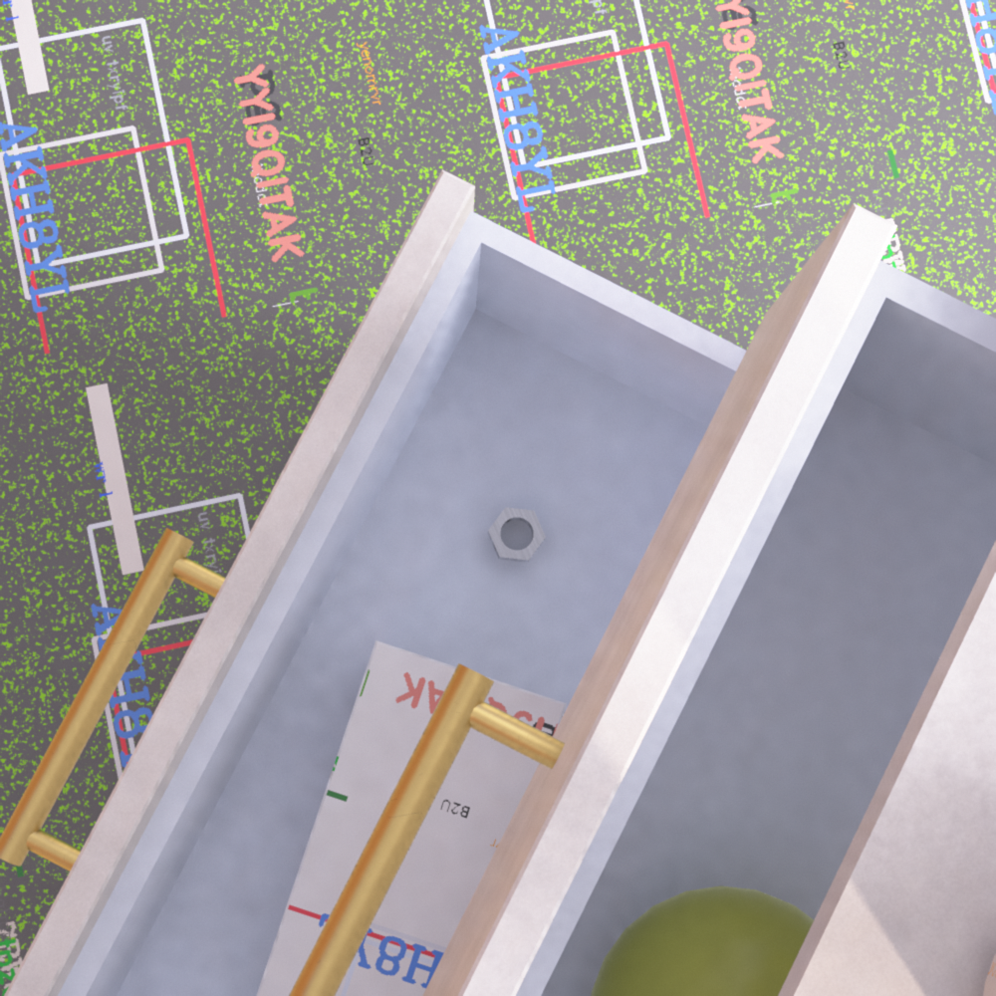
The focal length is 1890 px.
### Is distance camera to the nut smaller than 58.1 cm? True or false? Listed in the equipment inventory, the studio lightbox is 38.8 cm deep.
false

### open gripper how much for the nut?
approximately 1.9 cm

